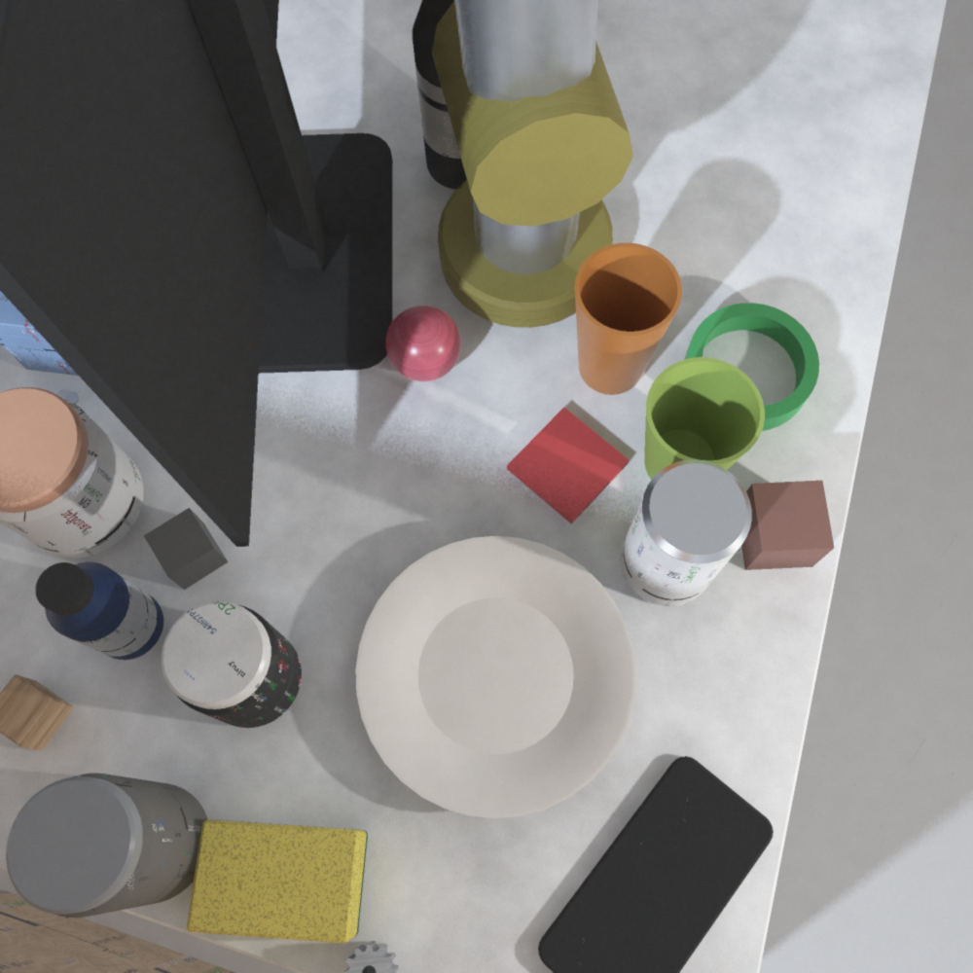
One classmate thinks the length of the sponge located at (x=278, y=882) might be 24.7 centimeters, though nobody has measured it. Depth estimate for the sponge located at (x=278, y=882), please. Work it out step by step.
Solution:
Actual size ≈ 10.2 cm
Opposite edges: (194, 875), (362, 887)
Apparent size = √((362 − 194)² + (887 − 875)²) = 168 px
Focal length ≈ 970 px
Distance from the camera = focal length × actual size ÷ apparent size = 970 × 10.2 ÷ 168 = 58.9 cm
